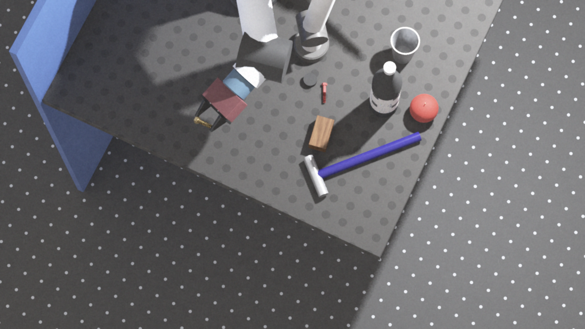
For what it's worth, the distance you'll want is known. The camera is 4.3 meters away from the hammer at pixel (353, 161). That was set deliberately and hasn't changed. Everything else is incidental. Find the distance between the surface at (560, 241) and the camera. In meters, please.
5.22 meters
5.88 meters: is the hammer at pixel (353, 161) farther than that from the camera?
no
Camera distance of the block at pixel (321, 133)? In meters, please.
4.31 meters
